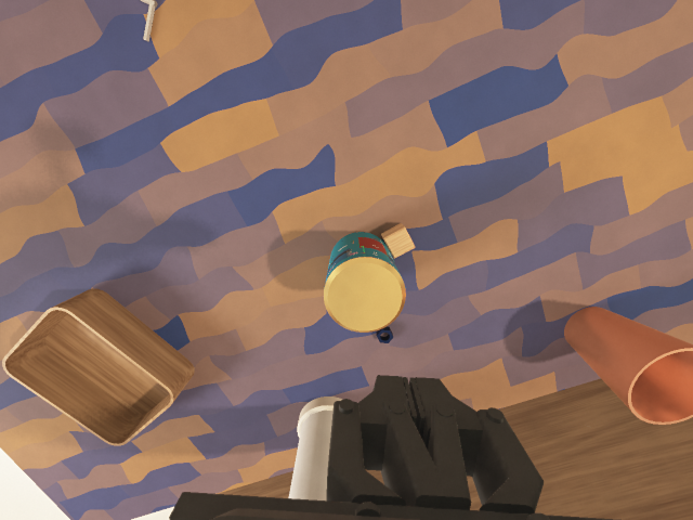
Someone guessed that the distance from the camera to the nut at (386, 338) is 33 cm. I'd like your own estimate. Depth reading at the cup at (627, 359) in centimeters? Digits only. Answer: 30.2
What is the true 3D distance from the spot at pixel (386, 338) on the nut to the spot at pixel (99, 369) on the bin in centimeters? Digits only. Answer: 40
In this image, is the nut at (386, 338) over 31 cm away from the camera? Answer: Yes.
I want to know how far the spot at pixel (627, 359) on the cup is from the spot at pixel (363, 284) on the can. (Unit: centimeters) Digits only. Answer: 28
